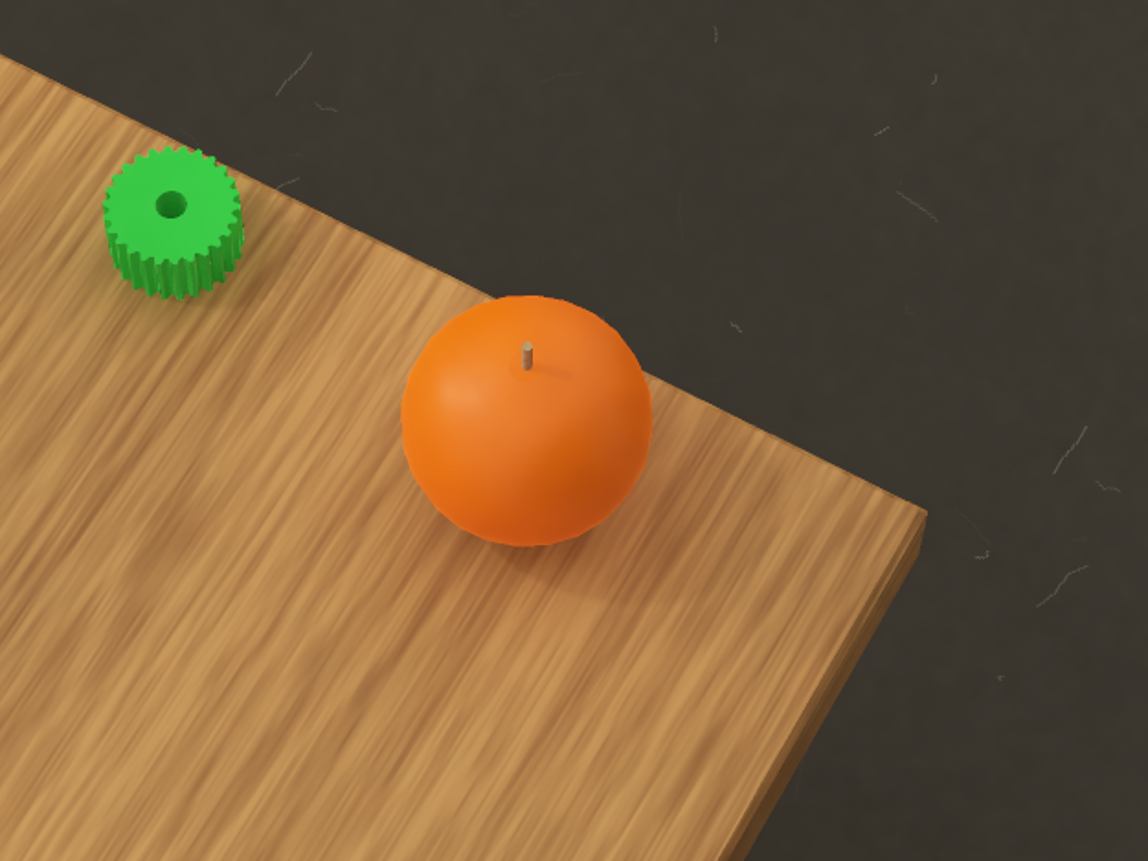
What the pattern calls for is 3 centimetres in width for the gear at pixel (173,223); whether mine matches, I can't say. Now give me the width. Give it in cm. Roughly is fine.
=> The span of the gear at pixel (173,223) from edge to edge is 4 centimetres.
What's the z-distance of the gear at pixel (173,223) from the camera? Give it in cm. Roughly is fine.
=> The depth at the gear at pixel (173,223) is 101 centimetres.
